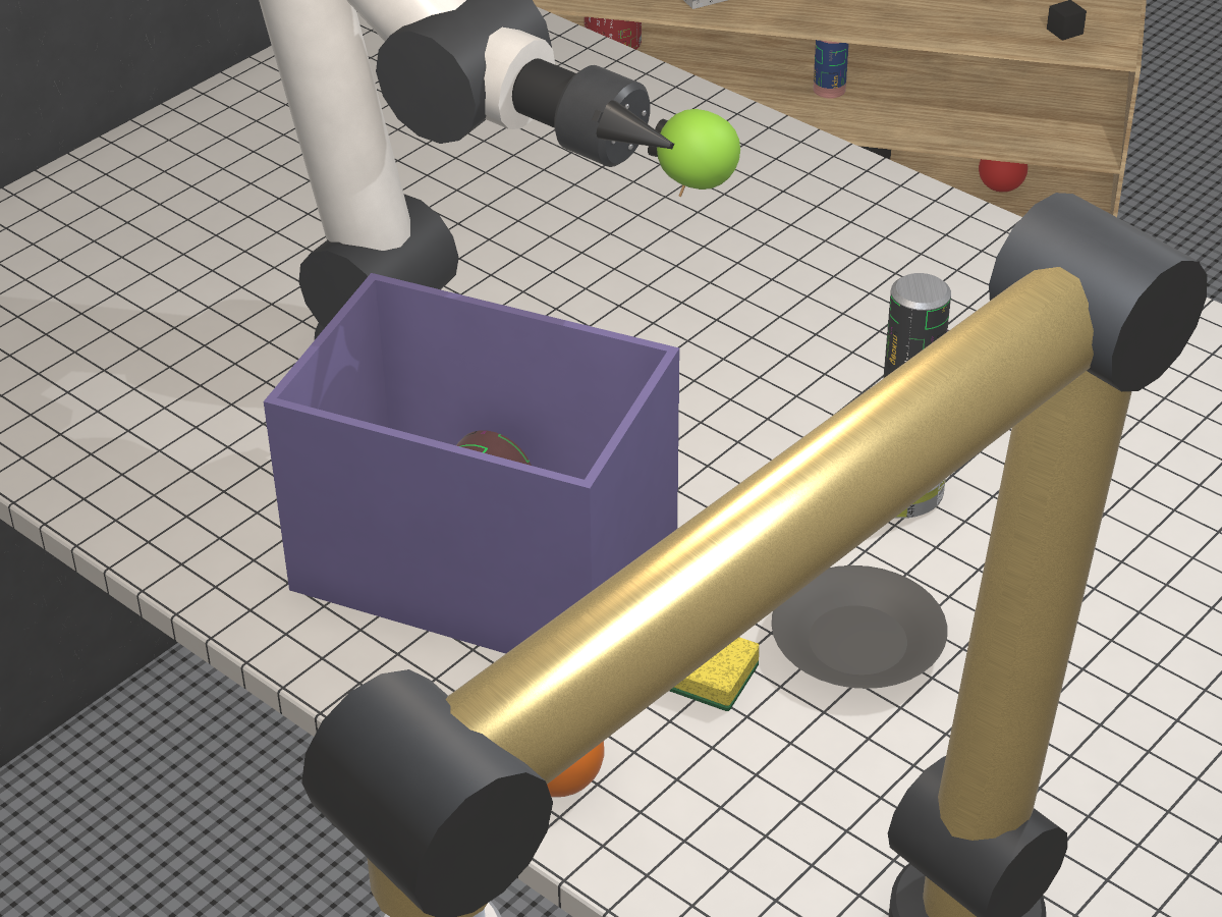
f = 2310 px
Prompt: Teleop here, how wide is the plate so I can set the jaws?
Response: About 15 cm.

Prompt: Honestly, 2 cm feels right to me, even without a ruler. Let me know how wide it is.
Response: About 15 cm.

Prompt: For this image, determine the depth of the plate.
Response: About 205 cm.

